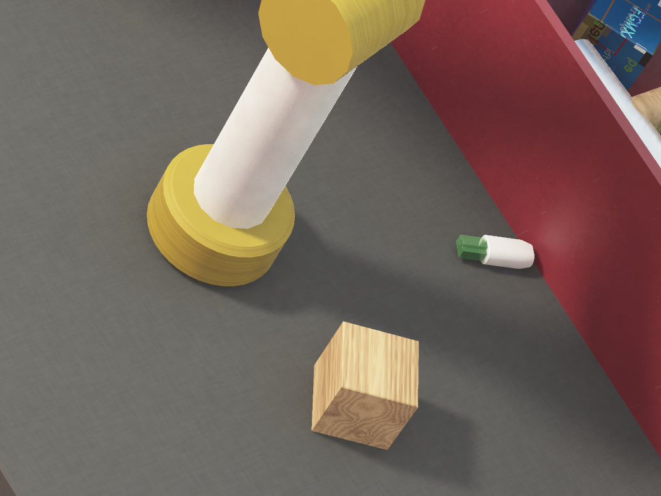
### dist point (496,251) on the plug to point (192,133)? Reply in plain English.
Point (496,251) on the plug and point (192,133) are 18 cm apart.

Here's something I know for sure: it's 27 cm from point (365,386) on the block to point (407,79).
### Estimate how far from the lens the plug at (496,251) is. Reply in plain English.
The distance between the lens and the plug at (496,251) is 169 cm.

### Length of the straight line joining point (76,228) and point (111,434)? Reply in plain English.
Taking depth into account, point (76,228) and point (111,434) are 13 cm apart.

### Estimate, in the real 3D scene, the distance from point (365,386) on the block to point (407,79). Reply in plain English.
The segment joining point (365,386) on the block and point (407,79) has a length of 27 cm.

